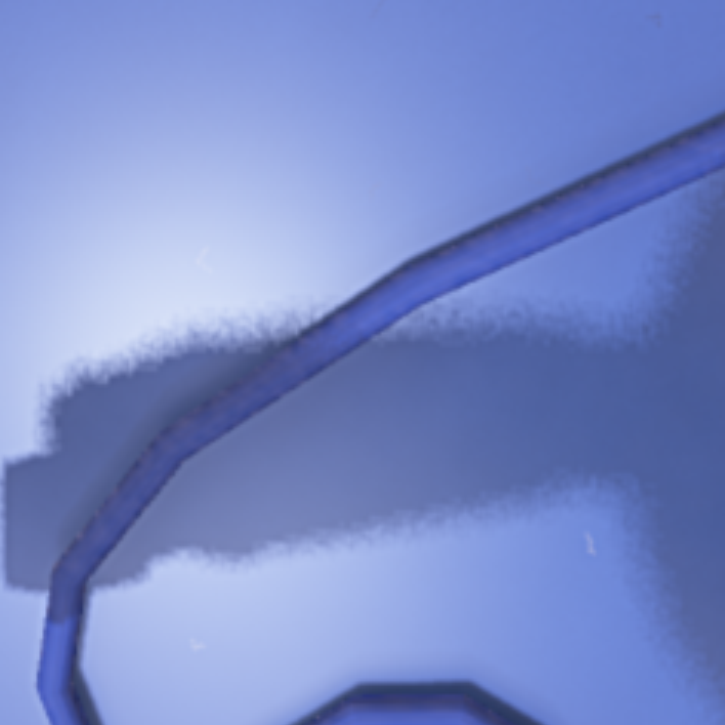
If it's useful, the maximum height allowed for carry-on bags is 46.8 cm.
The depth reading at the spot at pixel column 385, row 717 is 12.8 cm.
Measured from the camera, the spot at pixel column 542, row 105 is 11.3 cm away.
